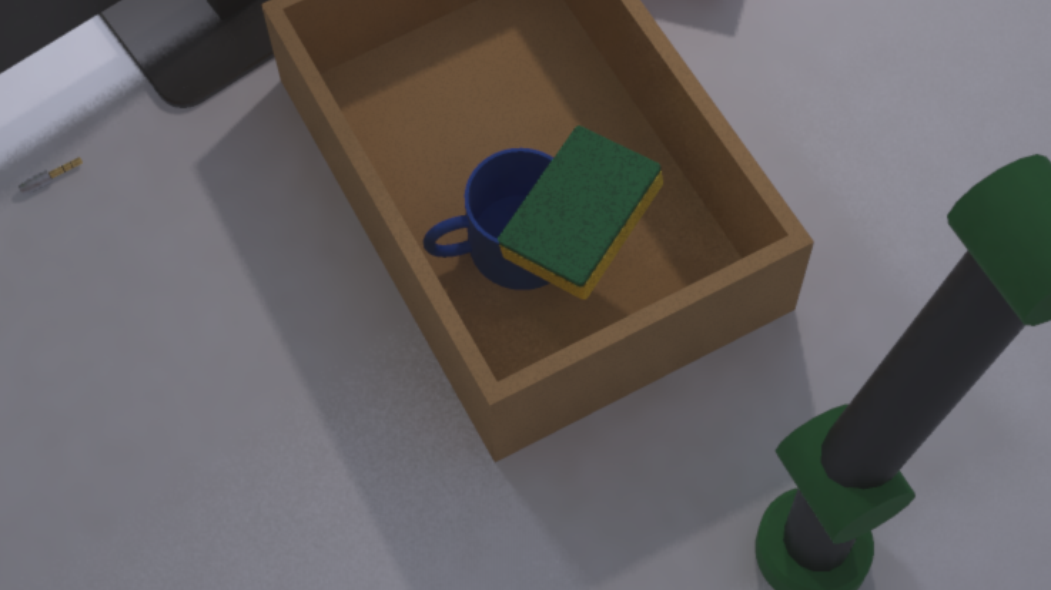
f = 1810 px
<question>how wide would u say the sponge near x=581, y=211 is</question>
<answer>It measures about 0.08 m.</answer>
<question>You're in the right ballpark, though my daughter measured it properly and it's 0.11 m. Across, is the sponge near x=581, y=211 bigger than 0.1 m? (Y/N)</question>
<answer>Y</answer>
